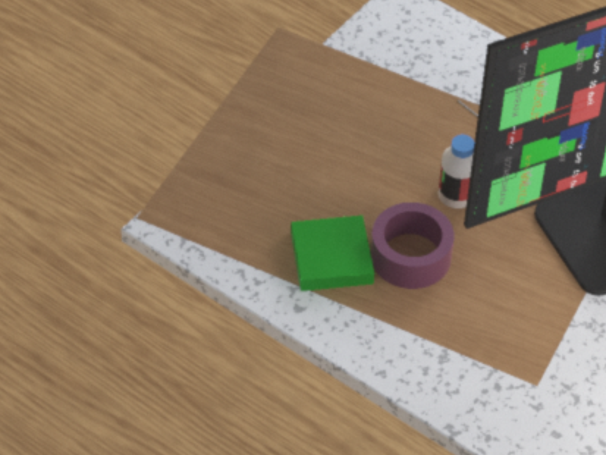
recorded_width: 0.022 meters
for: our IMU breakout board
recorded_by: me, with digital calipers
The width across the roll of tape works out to 0.1 meters.
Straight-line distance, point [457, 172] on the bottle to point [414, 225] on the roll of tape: 0.09 meters.
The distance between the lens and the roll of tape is 2.53 meters.
